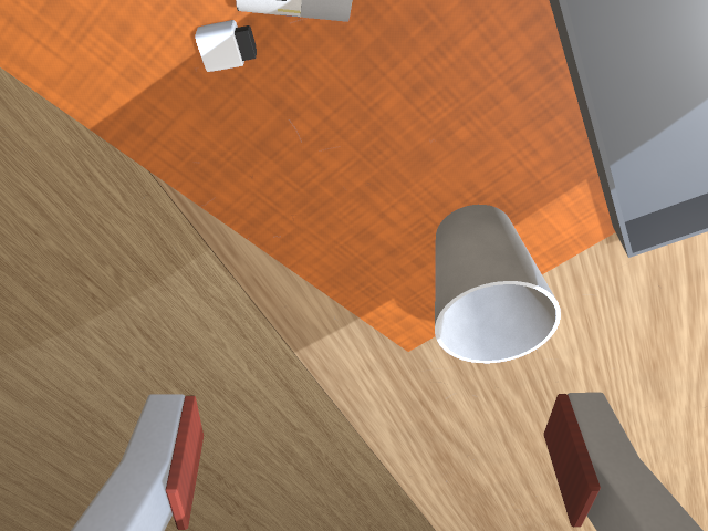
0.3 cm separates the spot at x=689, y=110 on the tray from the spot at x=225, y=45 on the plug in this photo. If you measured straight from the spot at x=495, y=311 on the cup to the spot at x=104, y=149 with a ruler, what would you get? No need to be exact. About 0.98 metres
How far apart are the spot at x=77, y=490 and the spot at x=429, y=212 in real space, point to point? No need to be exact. About 2.08 metres
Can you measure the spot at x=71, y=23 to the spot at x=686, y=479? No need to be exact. About 0.8 metres
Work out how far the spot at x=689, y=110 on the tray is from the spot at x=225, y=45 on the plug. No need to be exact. I think there's been a mix-up: it looks like 0.3 metres, not 0.3 cm.
